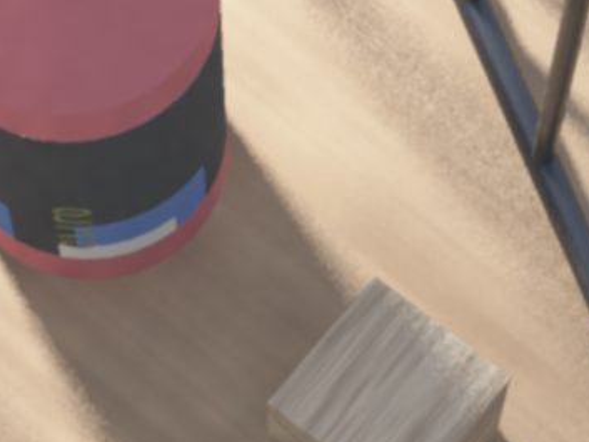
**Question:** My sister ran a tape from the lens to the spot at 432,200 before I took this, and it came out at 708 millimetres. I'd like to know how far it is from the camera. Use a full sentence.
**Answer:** The distance between the lens and the spot at 432,200 is 708 millimetres.

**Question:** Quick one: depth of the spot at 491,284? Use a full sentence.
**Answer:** The spot at 491,284 is at a depth of 700 millimetres.

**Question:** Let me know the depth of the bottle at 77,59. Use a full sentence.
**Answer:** The distance between the lens and the bottle at 77,59 is 597 millimetres.

